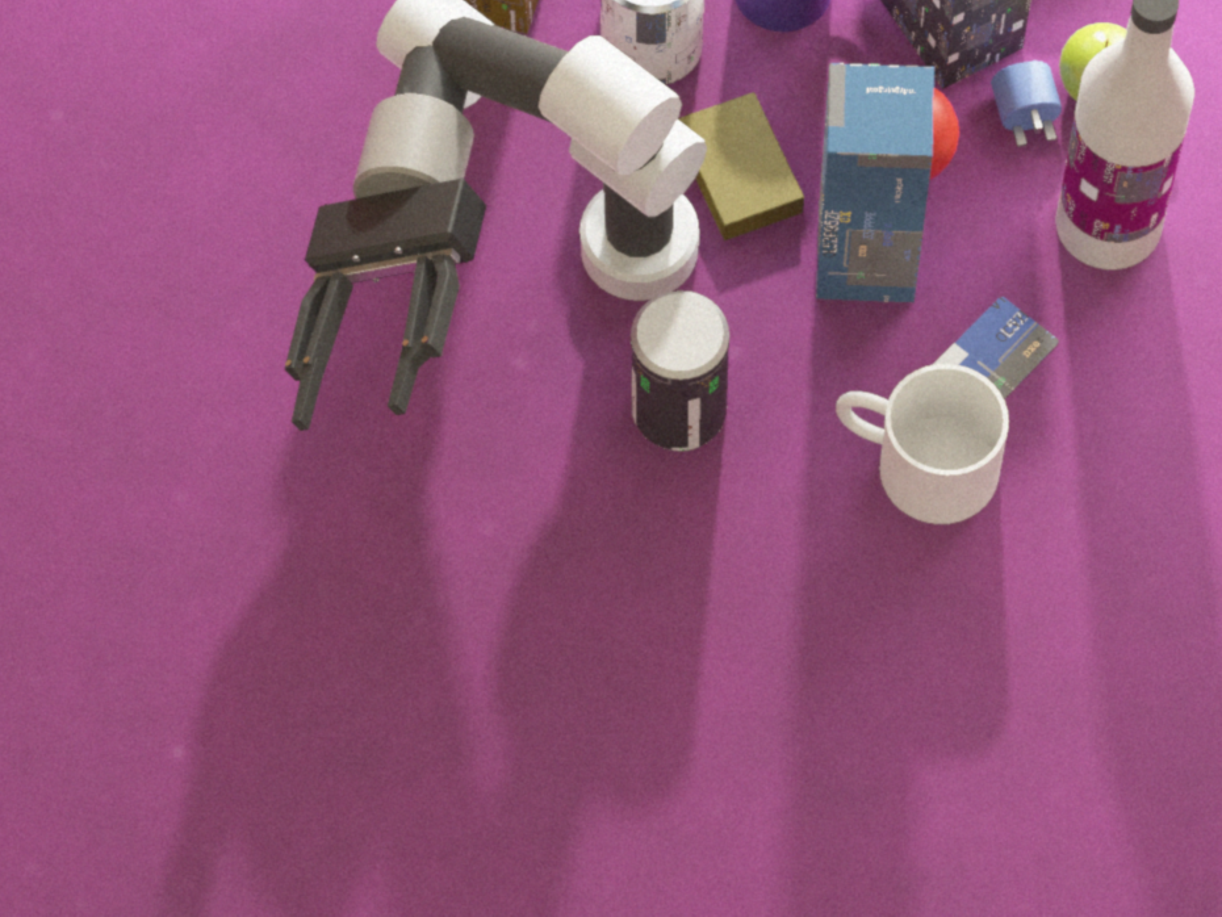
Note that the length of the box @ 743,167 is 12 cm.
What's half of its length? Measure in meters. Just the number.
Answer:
0.06
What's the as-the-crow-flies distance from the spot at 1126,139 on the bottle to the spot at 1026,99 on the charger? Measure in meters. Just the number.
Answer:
0.24
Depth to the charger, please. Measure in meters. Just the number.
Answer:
3.42
